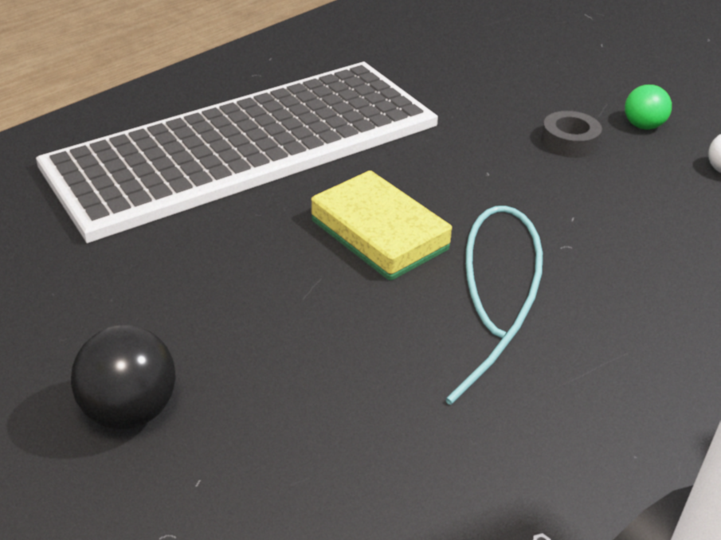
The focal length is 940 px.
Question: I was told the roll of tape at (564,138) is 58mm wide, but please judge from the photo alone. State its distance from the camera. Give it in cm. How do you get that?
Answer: Physical size ≈ 5.3 cm
Edges: (542, 128), (599, 140)
Apparent size = √((599 − 542)² + (140 − 128)²) = 58 px
Distance from the camera = focal length × physical size ÷ apparent size = 940 × 5.3 ÷ 58 = 85.9 cm
